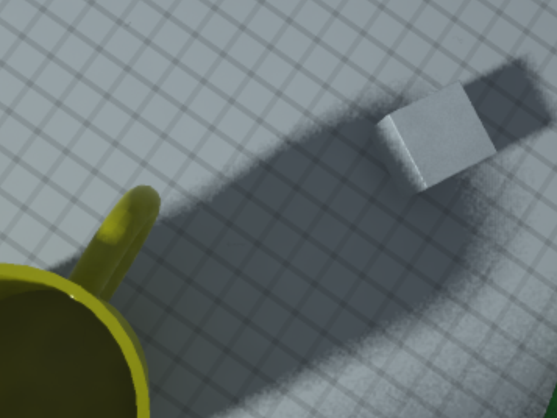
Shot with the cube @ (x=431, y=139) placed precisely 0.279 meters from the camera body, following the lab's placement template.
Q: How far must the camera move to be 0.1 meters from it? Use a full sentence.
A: That would be 0.179 meters.
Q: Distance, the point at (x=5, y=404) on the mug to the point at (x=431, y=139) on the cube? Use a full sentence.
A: The distance from the point at (x=5, y=404) on the mug to the point at (x=431, y=139) on the cube is 0.155 meters.
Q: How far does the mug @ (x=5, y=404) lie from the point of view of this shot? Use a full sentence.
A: The mug @ (x=5, y=404) is at a depth of 0.272 meters.
